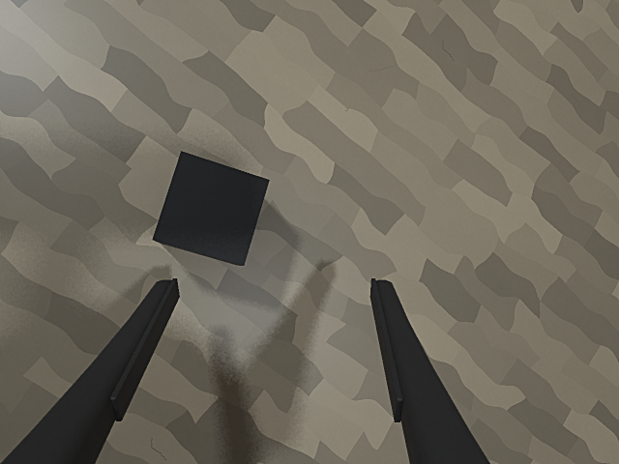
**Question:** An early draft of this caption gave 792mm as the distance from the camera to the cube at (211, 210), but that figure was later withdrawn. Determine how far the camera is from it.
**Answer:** Estimated at 122mm.

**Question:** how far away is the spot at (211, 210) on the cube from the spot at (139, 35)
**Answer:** About 65mm.

